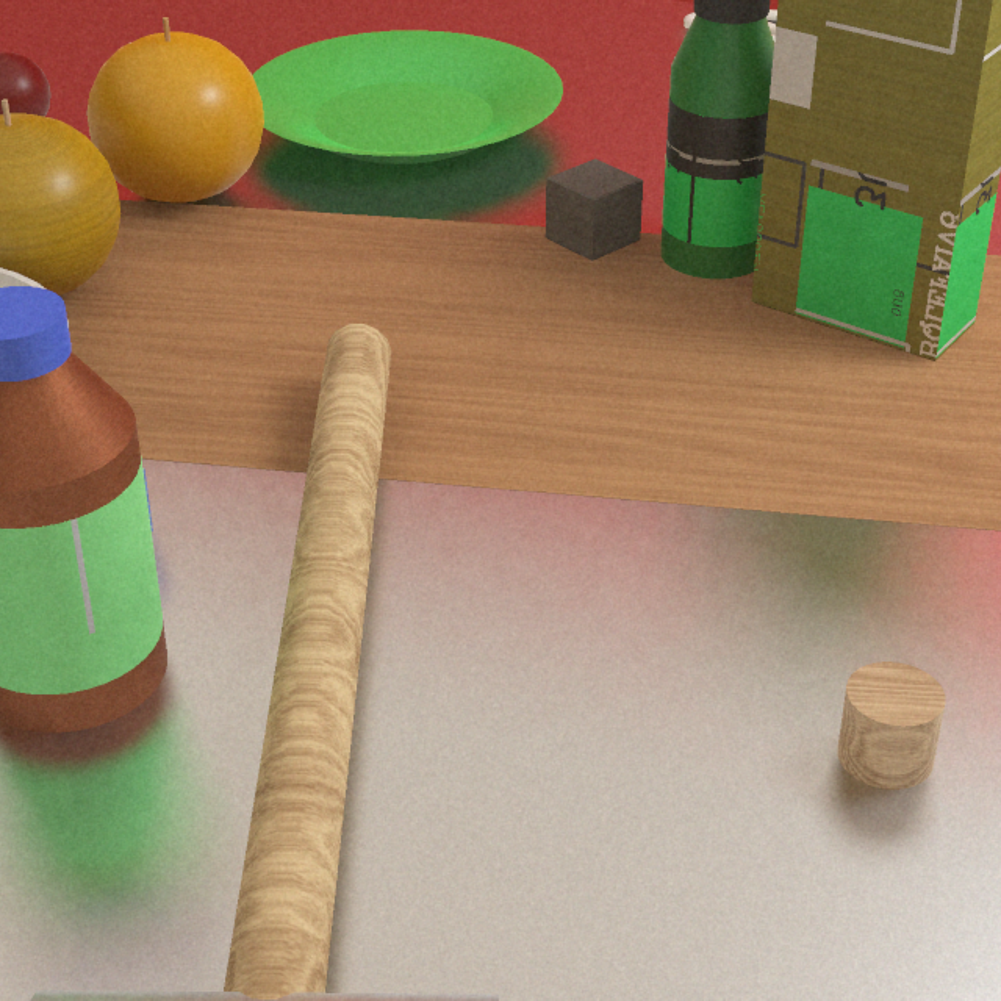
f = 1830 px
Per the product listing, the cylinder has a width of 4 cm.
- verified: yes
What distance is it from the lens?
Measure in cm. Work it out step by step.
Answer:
Real size = 4.0 cm (from the question)
Endpoints: (842, 717), (938, 733)
Size in pixels = √((938 − 842)² + (733 − 717)²) = 97 px
Distance from the camera = focal length × real size ÷ size in pixels = 1830 × 4.0 ÷ 97 = 75.5 cm
